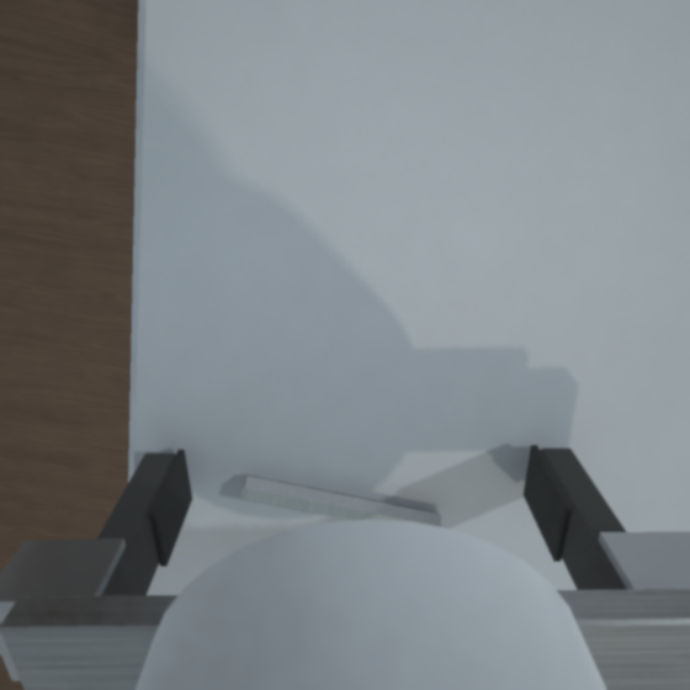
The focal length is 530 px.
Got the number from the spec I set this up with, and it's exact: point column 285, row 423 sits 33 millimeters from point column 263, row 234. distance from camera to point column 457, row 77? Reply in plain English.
The depth is 72 millimeters.
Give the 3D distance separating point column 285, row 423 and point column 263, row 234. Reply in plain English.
Straight line: 33 millimeters.
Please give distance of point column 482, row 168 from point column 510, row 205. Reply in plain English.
It comes to 7 millimeters.
